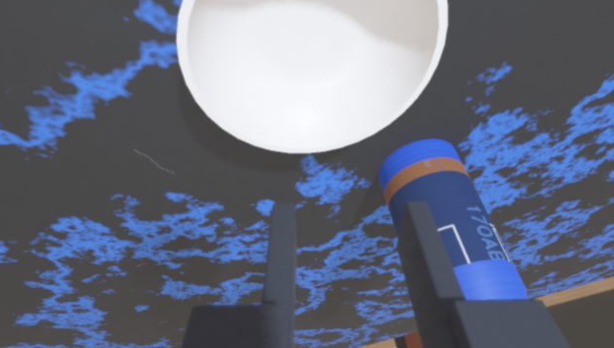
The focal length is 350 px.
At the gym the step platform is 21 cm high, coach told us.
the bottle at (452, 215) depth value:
18.1 cm
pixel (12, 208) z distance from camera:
21.3 cm
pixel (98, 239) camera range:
25.1 cm
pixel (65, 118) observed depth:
16.9 cm
